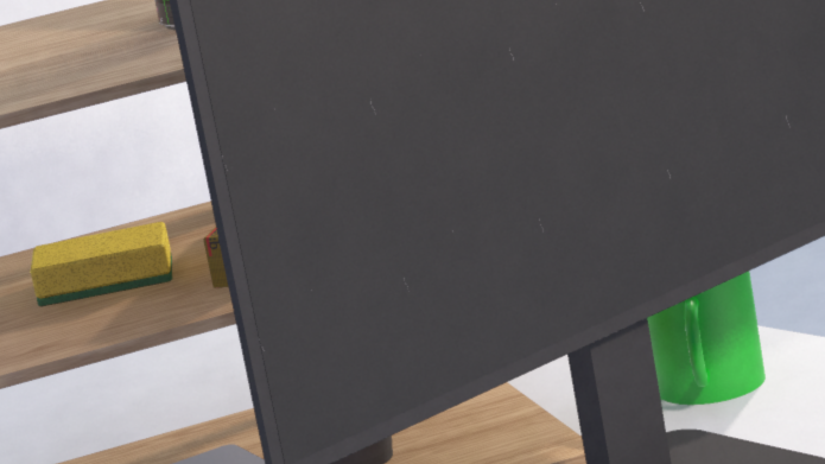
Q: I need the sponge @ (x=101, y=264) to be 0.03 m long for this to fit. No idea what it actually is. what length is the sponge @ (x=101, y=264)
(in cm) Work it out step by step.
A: Depth ≈ 225.1 cm
Opposite edges: (32, 277), (169, 250)
Span in the image = sqrt((169 - 32)^2 + (277 - 250)^2) = 140 px
Focal length ≈ 3130 px
Real span = depth * span in the image / focal length = 225.1 * 140 / 3130 = 10.1 cm
